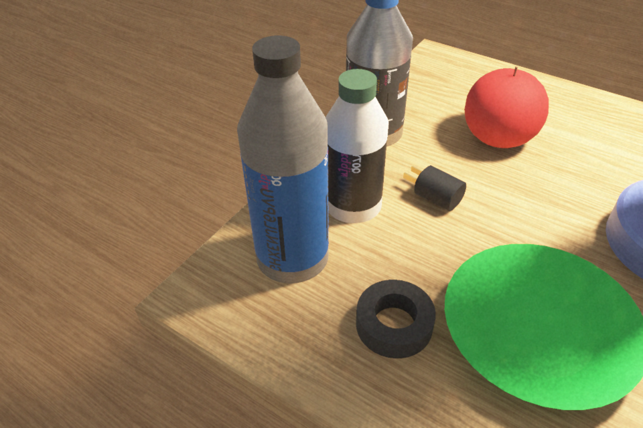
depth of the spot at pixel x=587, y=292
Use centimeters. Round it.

45 centimetres.

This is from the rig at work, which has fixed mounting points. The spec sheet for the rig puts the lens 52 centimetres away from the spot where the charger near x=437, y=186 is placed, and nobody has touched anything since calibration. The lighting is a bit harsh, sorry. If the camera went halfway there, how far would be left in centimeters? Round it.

26 centimetres.

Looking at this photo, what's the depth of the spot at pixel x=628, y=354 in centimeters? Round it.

41 centimetres.

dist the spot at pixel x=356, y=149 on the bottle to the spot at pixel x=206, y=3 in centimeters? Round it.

275 centimetres.

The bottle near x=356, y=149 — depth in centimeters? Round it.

46 centimetres.

